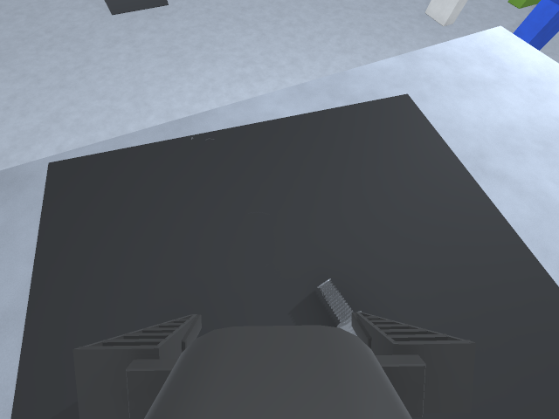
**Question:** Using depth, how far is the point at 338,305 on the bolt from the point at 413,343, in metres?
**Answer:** 0.06

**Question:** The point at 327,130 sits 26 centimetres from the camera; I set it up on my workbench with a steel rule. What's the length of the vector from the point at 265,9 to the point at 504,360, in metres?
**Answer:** 2.58

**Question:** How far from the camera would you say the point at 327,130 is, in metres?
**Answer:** 0.26

